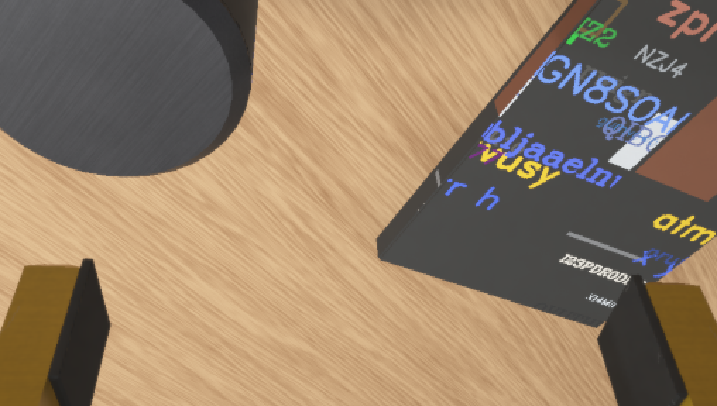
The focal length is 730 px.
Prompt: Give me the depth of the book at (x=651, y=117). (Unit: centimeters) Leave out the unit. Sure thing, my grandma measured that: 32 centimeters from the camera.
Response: 32

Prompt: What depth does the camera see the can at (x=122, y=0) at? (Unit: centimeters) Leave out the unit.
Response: 14.4

